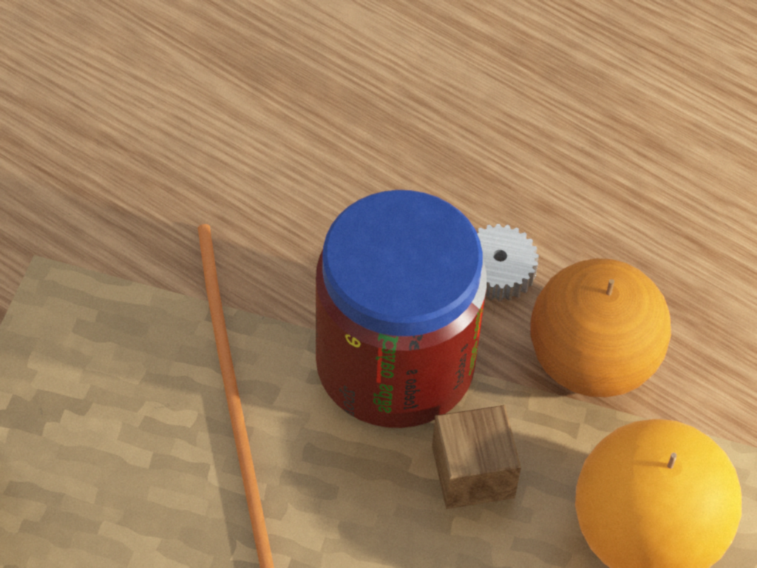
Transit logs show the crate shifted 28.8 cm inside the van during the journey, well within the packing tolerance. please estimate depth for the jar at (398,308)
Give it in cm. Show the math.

Actual span ≈ 7.5 cm
Edge pixels: (316, 308), (483, 308)
Span in the image = 483 - 316 = 167 px
Focal length ≈ 1850 px
Depth = focal length * actual span / span in the image = 1850 * 7.5 / 167 = 83.1 cm
